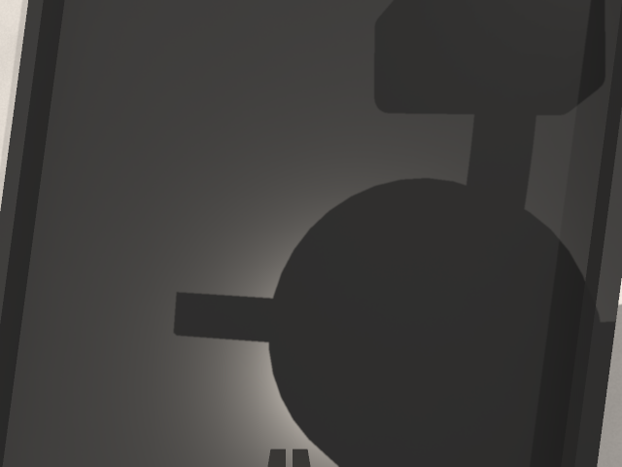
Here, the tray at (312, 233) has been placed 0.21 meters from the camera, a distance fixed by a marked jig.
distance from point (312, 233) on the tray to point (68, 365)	0.11 meters
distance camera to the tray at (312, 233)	0.21 meters
